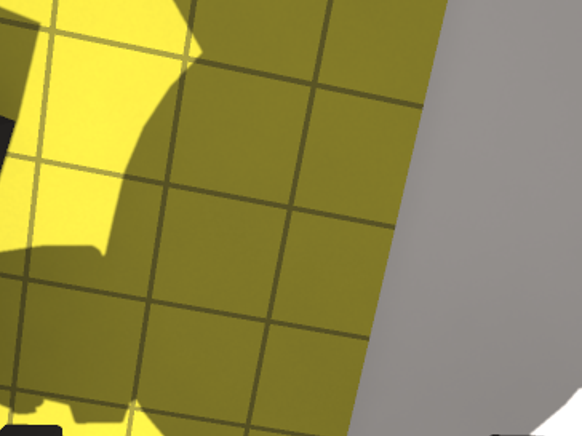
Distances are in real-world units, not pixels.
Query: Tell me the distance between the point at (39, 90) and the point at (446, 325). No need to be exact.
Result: 9 centimeters
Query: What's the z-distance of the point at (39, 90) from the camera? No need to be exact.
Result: 12 centimeters
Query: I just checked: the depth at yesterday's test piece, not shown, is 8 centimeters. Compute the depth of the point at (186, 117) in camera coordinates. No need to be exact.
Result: 13 centimeters
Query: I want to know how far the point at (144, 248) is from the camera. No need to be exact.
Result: 13 centimeters
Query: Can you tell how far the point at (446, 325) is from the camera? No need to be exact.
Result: 14 centimeters
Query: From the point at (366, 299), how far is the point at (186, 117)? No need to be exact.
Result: 5 centimeters
